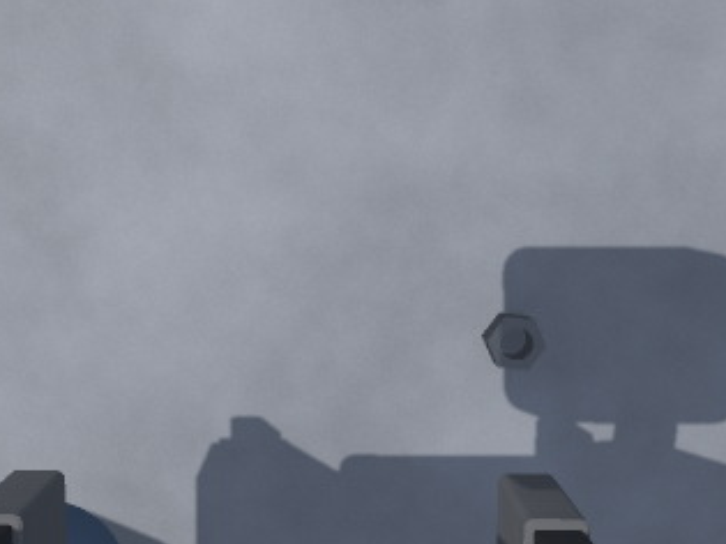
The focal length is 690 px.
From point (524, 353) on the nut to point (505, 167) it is 2.3 inches.
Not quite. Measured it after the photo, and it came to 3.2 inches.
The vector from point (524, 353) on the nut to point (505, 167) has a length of 3.2 inches.
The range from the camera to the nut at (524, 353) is 12.1 inches.
